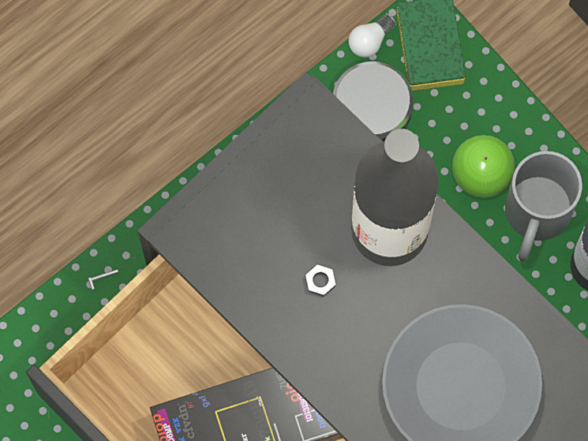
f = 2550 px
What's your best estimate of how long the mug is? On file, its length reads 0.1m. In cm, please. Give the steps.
Real size = 10.0 cm (as stated)
Answer: 10.0 cm
